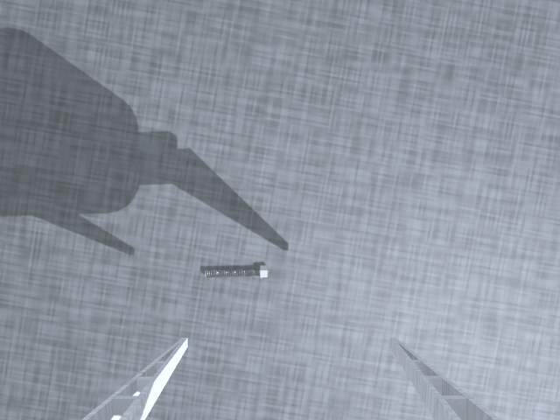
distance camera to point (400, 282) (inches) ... 9
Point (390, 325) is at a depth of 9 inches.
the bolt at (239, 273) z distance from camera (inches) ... 8.7
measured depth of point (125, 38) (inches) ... 8.6
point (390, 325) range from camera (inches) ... 9
